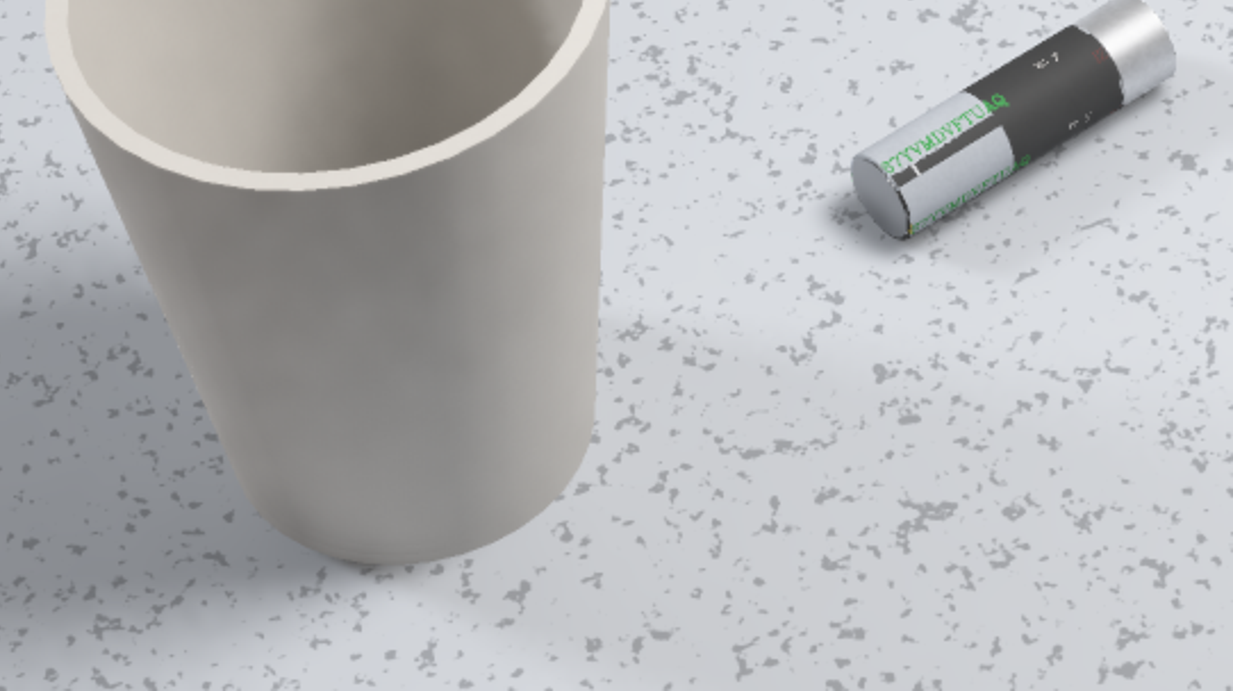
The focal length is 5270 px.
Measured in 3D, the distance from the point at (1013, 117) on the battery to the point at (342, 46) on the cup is 0.099 metres.
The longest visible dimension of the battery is 0.051 metres.
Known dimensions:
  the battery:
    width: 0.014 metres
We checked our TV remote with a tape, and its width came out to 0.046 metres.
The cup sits 0.746 metres from the camera.
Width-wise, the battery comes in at 0.014 metres.
